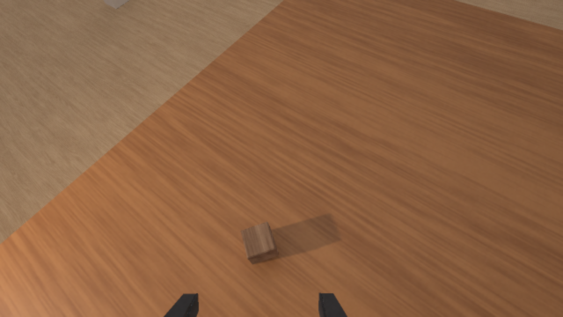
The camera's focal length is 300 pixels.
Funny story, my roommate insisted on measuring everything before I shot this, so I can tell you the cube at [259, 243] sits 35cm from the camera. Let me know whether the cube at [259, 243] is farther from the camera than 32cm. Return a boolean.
true
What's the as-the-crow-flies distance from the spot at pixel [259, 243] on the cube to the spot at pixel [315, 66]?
33.7cm
